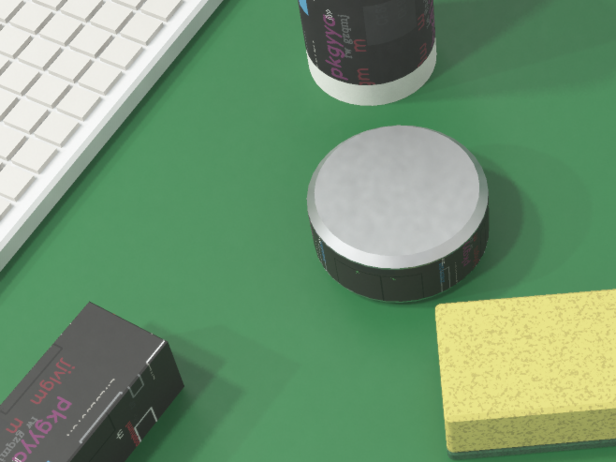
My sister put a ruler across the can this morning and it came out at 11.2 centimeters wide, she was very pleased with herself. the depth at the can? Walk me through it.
Physical size = 11.2 cm (as stated)
Endpoints: (309, 217), (488, 211)
Apparent size = √((488 - 309)² + (217 - 211)²) = 179 px
Focal length ≈ 1470 px
Depth = focal length · physical size / apparent size = 1470 · 11.2 / 179 = 92.0 cm
